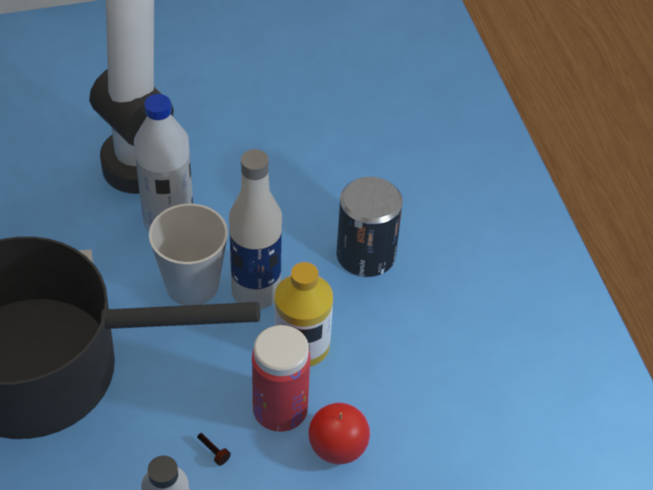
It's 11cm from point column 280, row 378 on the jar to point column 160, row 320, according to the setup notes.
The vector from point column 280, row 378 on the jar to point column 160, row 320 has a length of 11cm.
